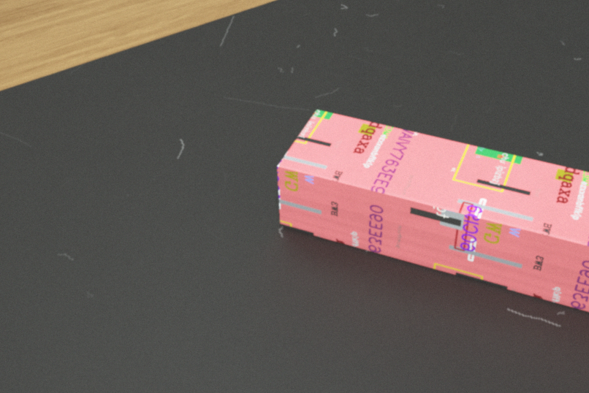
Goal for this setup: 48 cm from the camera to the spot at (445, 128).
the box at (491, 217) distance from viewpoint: 33 cm
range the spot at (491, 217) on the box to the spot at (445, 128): 11 cm
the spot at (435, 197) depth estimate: 34 cm
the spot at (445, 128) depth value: 43 cm
